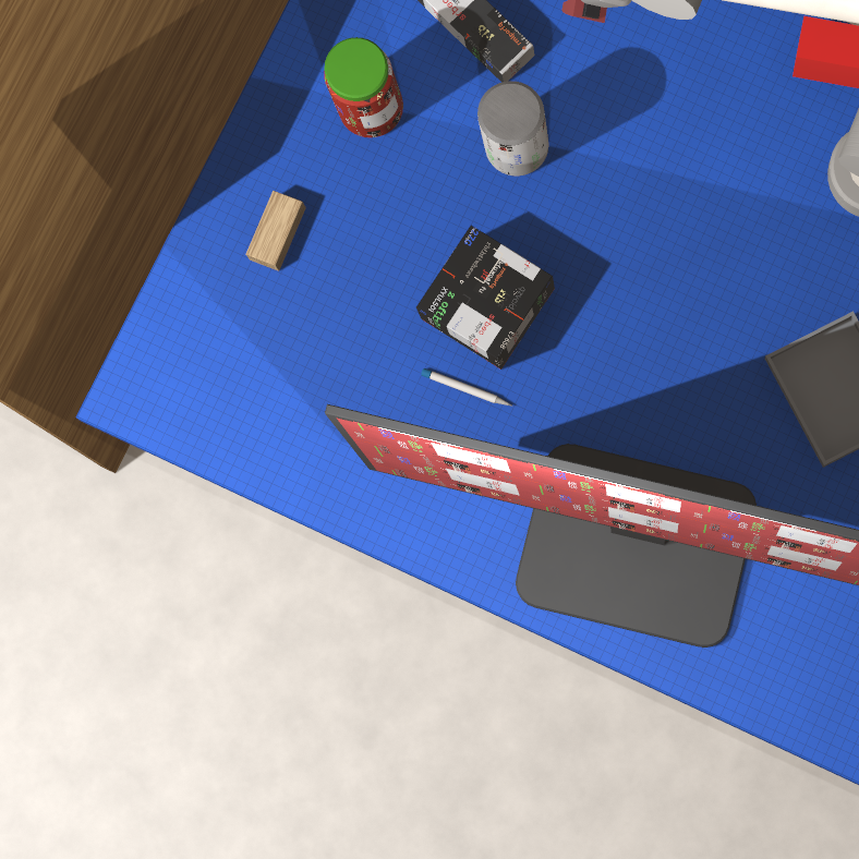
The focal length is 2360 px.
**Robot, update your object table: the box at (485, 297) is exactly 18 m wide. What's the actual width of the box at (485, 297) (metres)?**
18 m can't be right. It looks like about 0.11 m.

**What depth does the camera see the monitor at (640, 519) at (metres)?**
2.13 m

